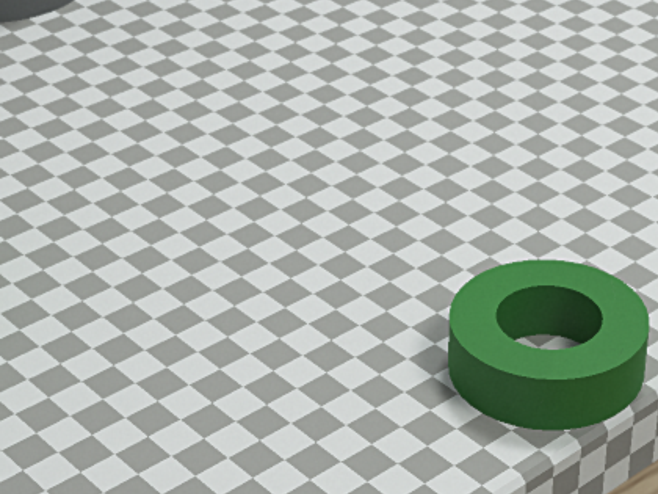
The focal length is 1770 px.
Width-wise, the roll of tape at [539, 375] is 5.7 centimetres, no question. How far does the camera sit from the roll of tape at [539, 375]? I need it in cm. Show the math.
Physical size = 5.7 cm (your figure)
Opposite edges: (448, 335), (645, 353)
Size in the image = √((645 − 448)² + (353 − 335)²) = 198 px
Distance = focal length × physical size / size in the image = 1770 × 5.7 / 198 = 51.0 cm
